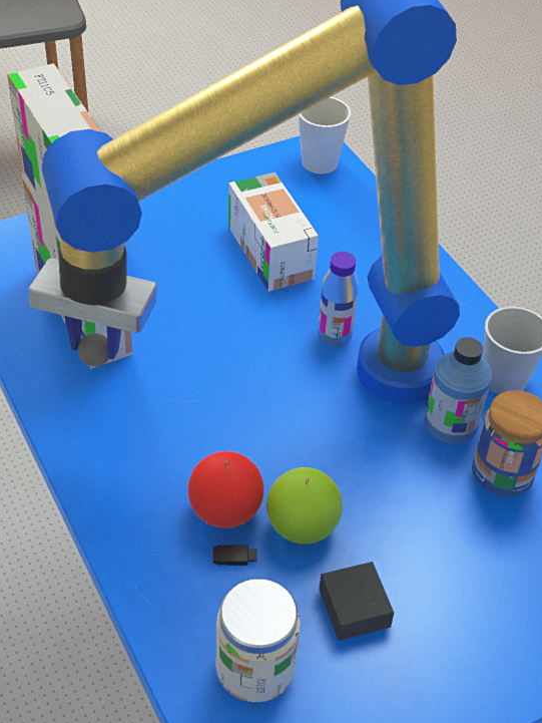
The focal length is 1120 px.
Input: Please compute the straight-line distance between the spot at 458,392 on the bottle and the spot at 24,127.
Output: 564 mm
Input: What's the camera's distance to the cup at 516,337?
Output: 1350 mm
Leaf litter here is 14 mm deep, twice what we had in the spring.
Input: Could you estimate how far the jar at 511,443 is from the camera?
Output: 1179 mm
